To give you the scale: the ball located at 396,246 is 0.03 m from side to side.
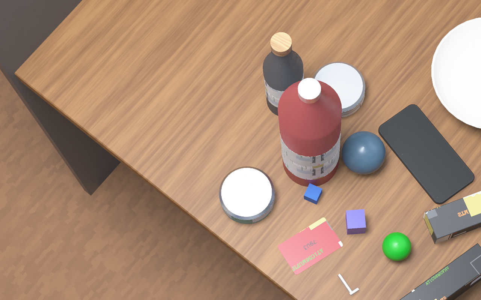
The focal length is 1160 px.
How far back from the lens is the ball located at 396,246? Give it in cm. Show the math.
True size ≈ 3.0 cm, as given
Edge pixels: (382, 246), (411, 246)
Apparent size = 411 − 382 = 29 px
Distance from the camera = focal length × true size / apparent size = 1160 × 3.0 / 29 = 120.0 cm
